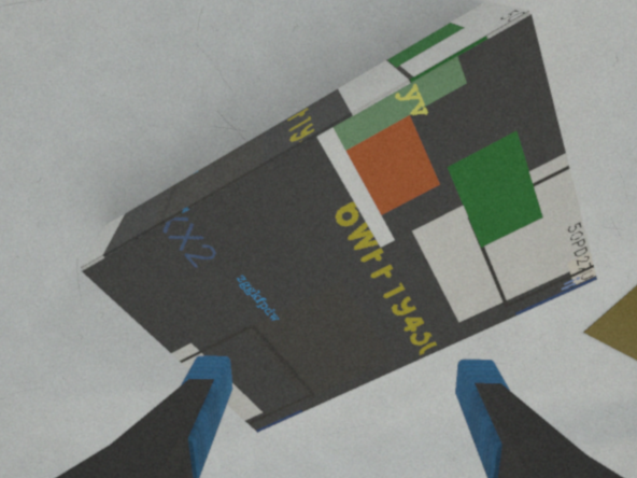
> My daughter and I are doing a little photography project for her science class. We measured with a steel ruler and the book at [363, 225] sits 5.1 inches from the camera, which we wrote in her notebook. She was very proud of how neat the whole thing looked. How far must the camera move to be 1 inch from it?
It works out to 4.1 inches.
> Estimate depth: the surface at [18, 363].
Depth: 6.9 inches.
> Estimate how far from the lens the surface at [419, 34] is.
The depth is 5 inches.
